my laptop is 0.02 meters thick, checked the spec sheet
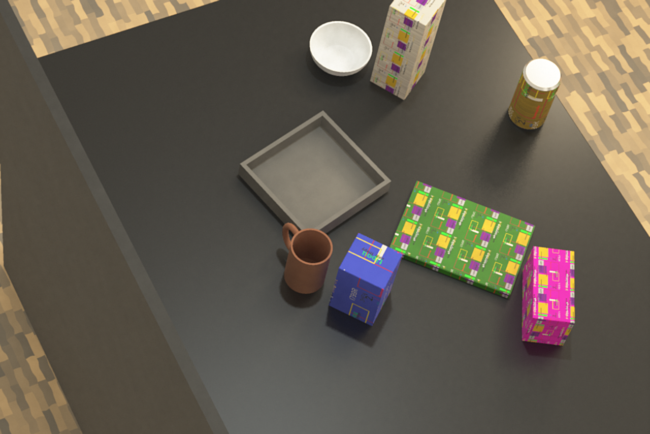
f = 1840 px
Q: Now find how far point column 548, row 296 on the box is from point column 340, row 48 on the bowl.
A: I'd say 0.6 meters.
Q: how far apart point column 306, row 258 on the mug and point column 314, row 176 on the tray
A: Estimated: 0.16 meters.
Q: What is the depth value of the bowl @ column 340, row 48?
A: Roughly 3.18 meters from the viewpoint.
